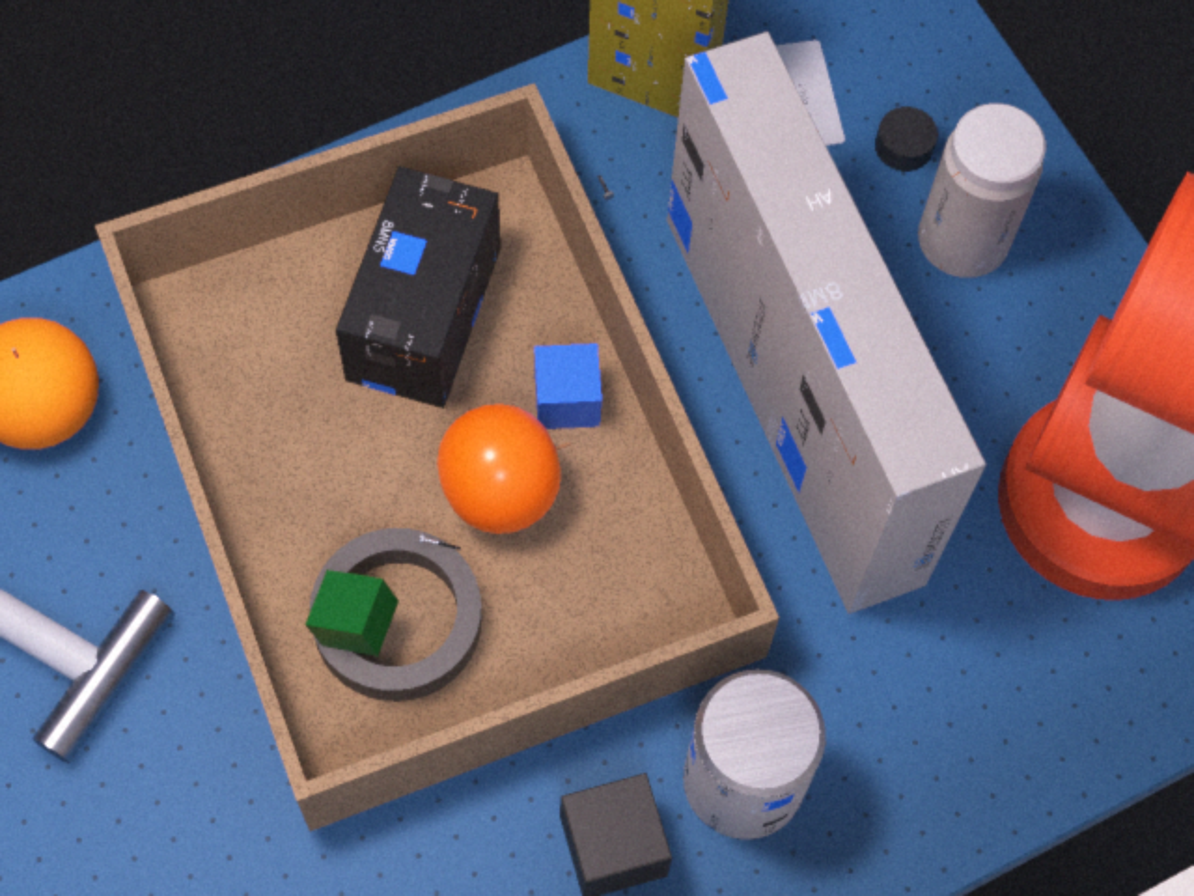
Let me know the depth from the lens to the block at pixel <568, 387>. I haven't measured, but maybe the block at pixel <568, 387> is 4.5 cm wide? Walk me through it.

Physical size: about 4.0 cm
Opposite edges: (535, 388), (599, 385)
Apparent size = sqrt((599 - 535)^2 + (388 - 385)^2) = 64 px
Focal length: about 2090 px
Distance = focal length * physical size / apparent size = 2090 * 4.0 / 64 = 130.6 cm
